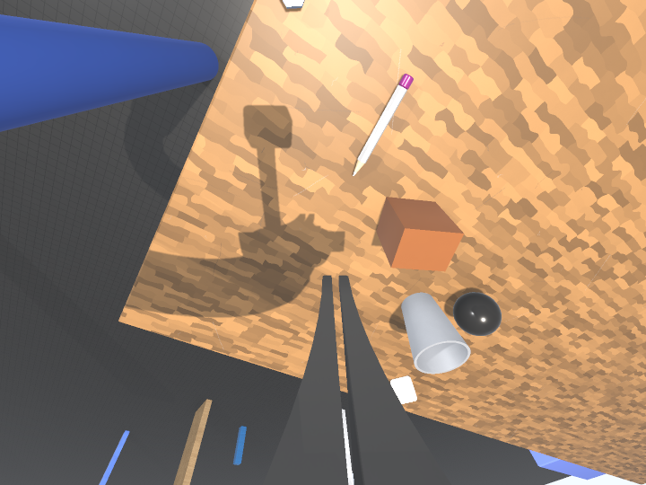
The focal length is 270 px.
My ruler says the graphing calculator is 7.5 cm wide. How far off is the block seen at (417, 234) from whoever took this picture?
approximately 24.2 cm
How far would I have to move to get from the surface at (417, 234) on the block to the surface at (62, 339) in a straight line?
approximately 186.5 cm
